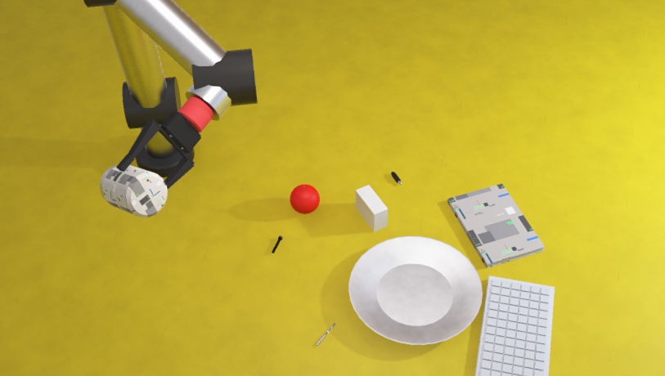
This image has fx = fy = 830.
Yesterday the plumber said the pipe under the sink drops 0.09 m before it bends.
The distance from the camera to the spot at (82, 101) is 2.07 m.
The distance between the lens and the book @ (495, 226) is 1.75 m.
